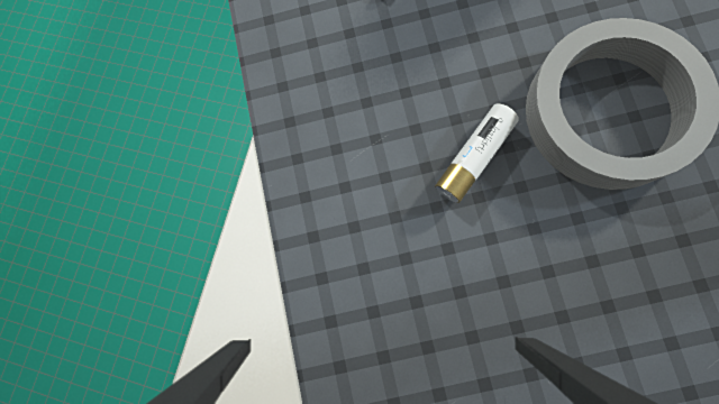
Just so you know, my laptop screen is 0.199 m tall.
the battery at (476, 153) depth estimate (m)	0.262
